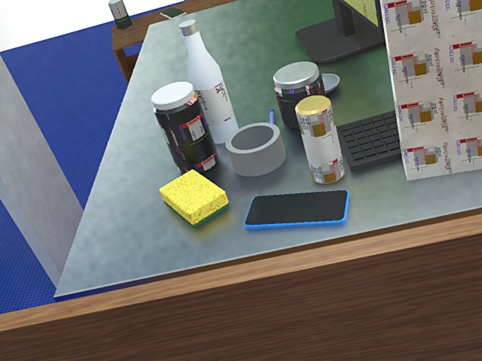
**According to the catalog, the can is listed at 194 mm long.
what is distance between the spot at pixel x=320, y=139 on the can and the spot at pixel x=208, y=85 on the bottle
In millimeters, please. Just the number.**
381

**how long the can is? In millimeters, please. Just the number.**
194

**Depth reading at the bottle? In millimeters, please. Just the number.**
1470

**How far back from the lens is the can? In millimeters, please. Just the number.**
1221

